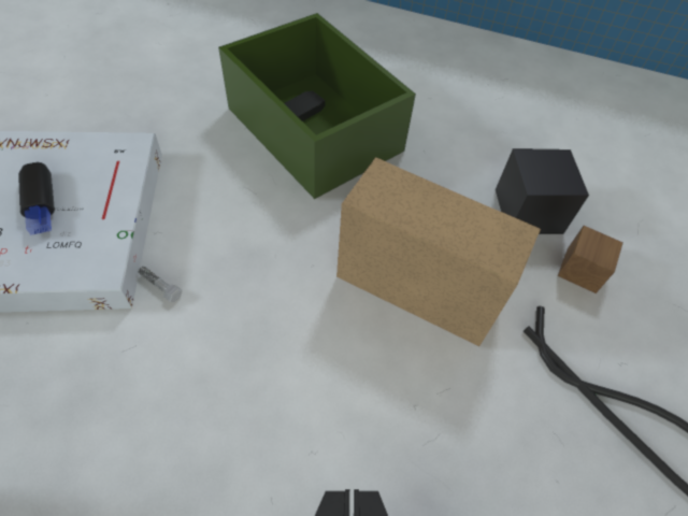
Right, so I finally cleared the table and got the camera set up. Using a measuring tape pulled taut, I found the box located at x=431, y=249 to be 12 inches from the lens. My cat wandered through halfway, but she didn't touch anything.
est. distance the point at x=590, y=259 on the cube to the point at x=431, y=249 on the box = 5.6 inches
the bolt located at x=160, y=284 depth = 14.4 inches
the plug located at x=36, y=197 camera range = 14.3 inches
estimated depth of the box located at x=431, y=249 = 12 inches
